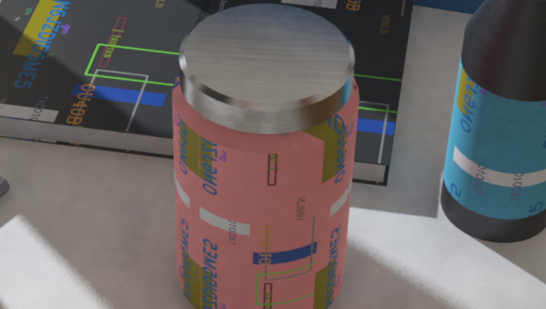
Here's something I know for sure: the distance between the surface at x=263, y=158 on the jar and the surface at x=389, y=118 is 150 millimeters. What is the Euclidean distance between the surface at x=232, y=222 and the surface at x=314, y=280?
44 millimeters.
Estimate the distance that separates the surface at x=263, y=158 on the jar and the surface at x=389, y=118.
150 millimeters.
